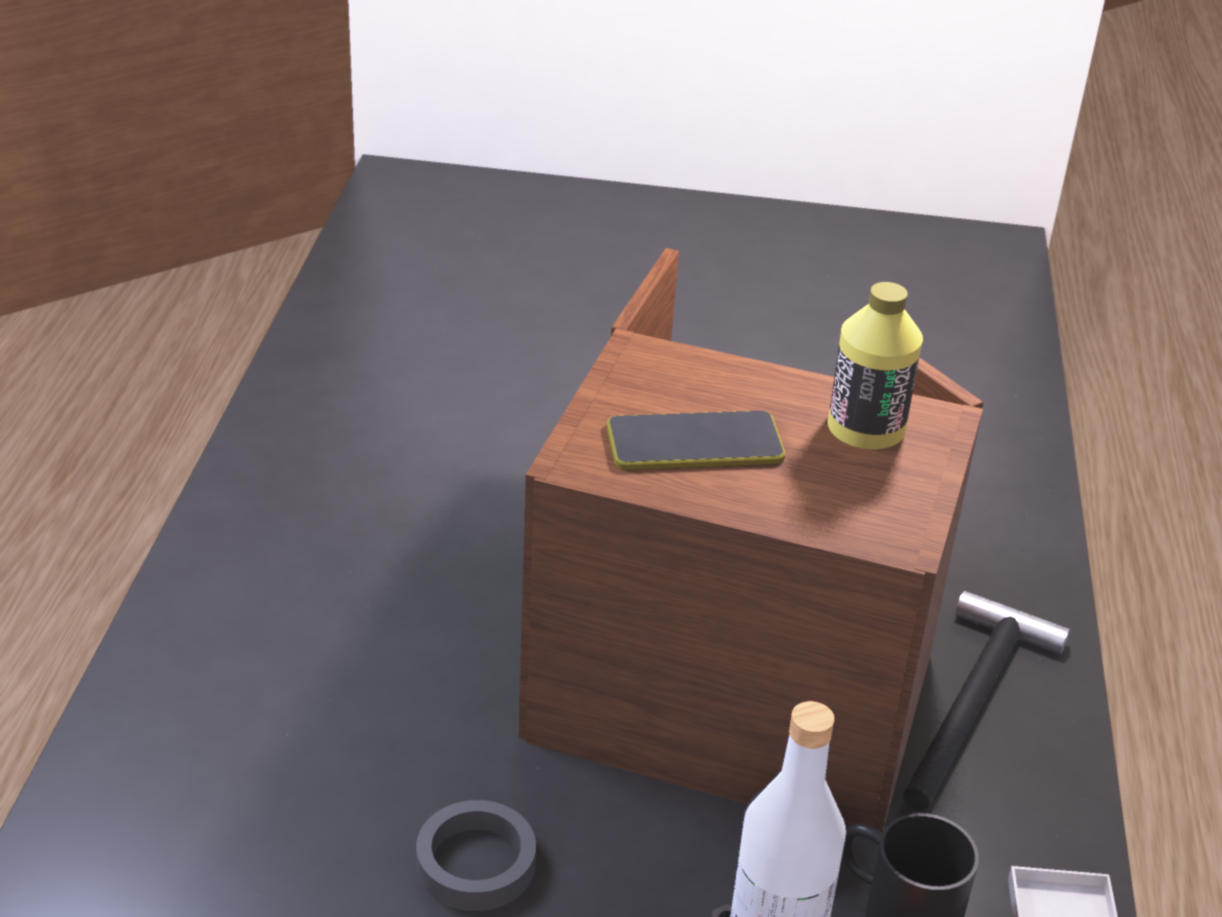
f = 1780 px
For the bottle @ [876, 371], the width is 7 centimetres.
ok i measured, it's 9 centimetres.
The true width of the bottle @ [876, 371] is 9 centimetres.
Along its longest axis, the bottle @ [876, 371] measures 20 centimetres.
